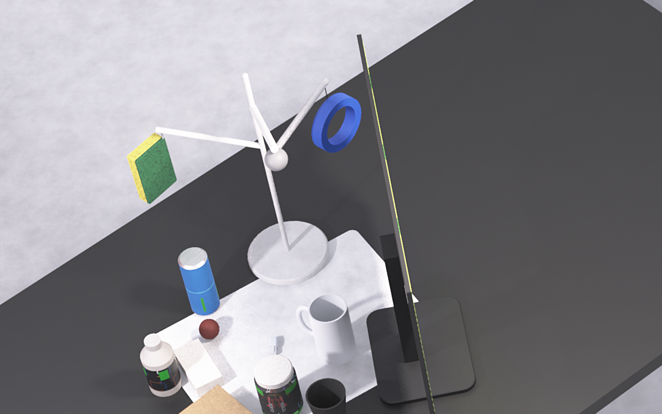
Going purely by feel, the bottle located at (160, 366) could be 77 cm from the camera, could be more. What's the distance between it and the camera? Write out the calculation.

Actual size ≈ 5.7 cm
Endpoints: (144, 370), (176, 359)
Size in pixels = √((176 − 144)² + (370 − 359)²) = 34 px
Focal length ≈ 2490 px
Depth = focal length × actual size / size in pixels = 2490 × 5.7 / 34 = 417.4 cm
